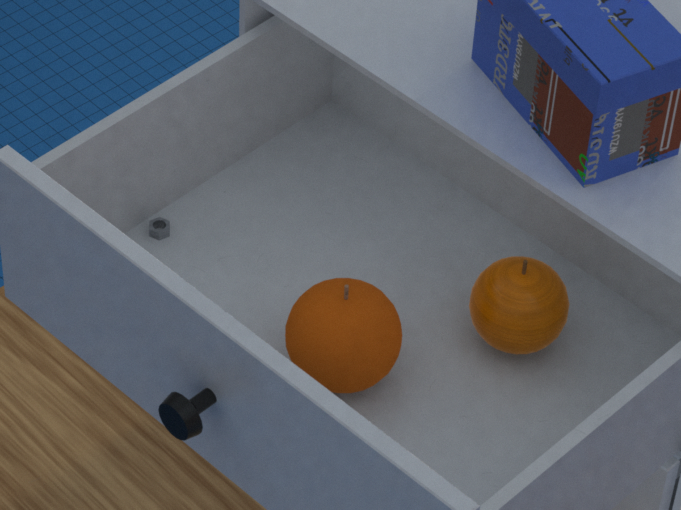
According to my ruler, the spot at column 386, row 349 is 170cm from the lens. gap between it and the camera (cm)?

170cm

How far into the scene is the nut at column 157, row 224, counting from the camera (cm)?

about 186.3cm

